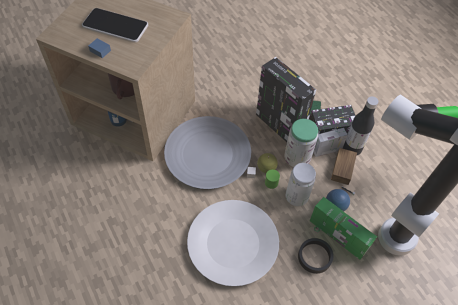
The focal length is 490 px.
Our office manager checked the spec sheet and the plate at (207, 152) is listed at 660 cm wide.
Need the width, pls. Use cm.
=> Roughly 26 cm. The 660 cm figure must have the wrong number or unit.
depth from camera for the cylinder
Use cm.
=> Roughly 142 cm.
